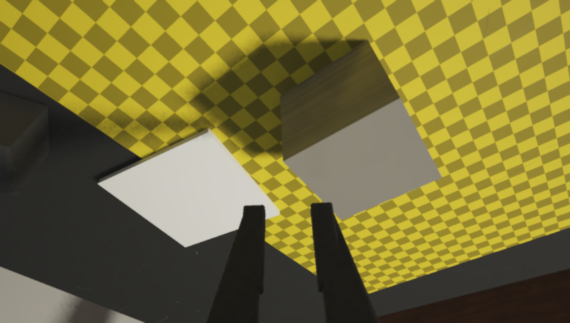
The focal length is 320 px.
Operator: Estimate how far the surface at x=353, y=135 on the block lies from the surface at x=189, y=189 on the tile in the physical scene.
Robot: A straight line from the surface at x=189, y=189 on the tile to the surface at x=353, y=135 on the block would be 0.126 m long.
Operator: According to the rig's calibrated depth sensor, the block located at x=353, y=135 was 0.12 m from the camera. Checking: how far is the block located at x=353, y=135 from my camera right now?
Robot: The camera is separated from the block located at x=353, y=135 by 0.12 m.
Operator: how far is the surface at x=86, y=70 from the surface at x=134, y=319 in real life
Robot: Taking depth into account, the surface at x=134, y=319 and the surface at x=86, y=70 are 0.541 m apart.
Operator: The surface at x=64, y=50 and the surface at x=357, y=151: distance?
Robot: The 3D distance between the surface at x=64, y=50 and the surface at x=357, y=151 comes to 0.139 m.
